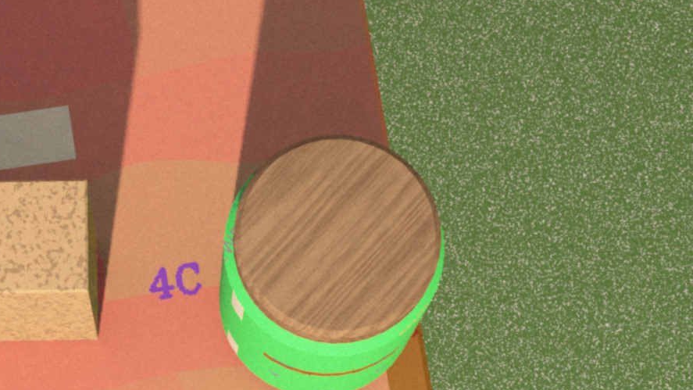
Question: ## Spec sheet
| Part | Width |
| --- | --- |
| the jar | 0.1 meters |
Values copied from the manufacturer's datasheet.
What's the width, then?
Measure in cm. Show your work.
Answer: Real span = 10.0 cm, as given
Answer: 10.0 cm
